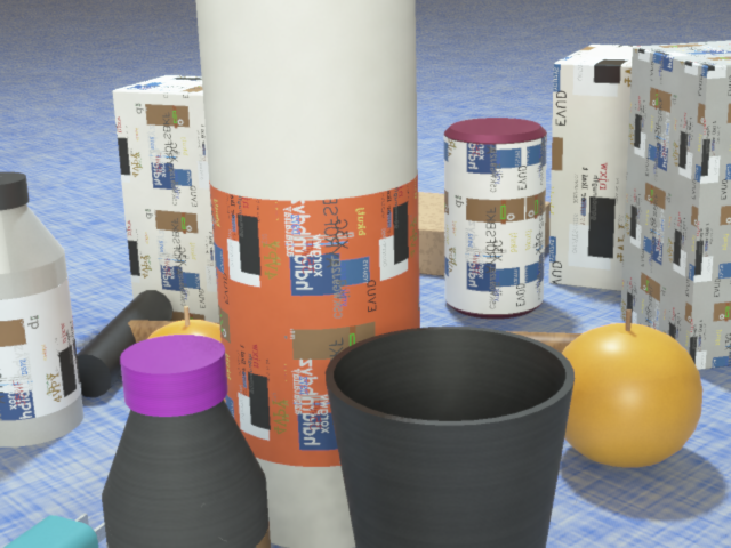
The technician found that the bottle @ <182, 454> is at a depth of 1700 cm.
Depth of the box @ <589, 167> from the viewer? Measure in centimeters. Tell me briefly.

77.5 cm.

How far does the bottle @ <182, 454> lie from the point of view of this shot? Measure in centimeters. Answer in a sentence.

Roughly 32.4 cm. The 1700 cm figure must have the wrong number or unit.

